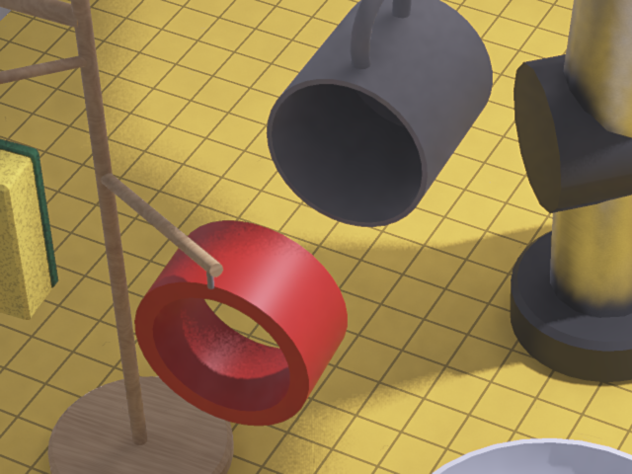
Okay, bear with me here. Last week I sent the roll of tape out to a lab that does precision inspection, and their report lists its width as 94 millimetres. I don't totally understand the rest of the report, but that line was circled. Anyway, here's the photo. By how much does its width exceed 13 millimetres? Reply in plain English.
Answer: That would be 81 millimetres.
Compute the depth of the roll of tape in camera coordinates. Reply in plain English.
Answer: Depth: 1177 millimetres.
